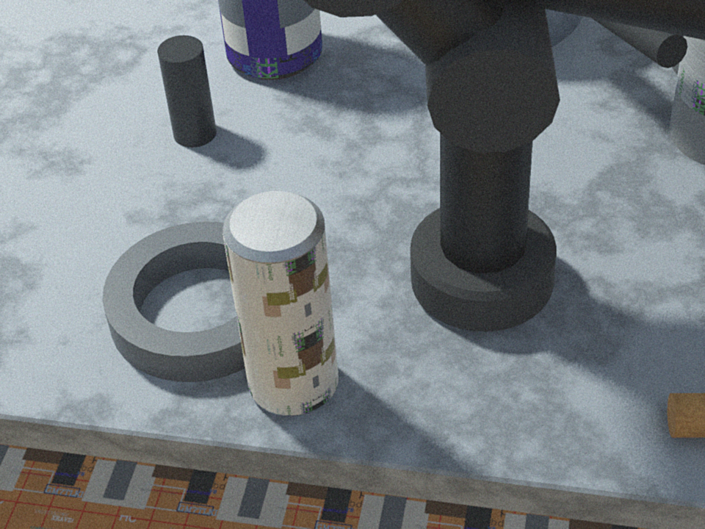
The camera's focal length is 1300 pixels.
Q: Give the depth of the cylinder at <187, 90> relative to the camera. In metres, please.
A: 0.889
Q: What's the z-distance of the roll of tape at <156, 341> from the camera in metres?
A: 0.766
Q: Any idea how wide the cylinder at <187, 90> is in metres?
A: 0.031
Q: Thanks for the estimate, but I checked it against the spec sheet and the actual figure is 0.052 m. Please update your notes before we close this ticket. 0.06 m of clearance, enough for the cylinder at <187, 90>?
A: yep
